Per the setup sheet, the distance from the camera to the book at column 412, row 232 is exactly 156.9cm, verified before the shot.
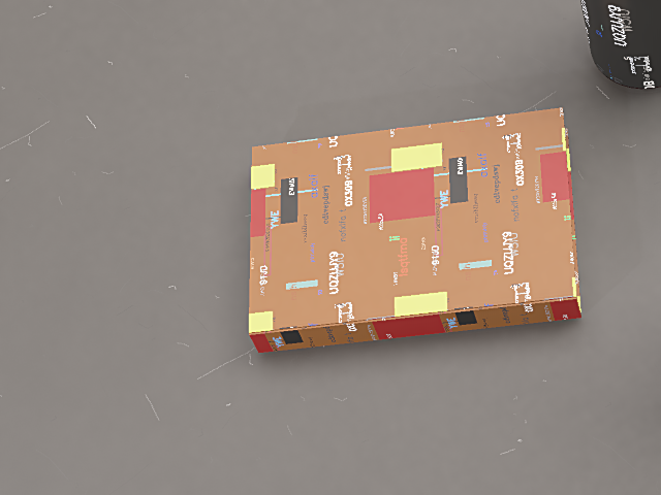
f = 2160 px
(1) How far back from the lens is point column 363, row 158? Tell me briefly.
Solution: That's 161.2cm.
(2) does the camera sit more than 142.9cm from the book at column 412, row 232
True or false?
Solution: true
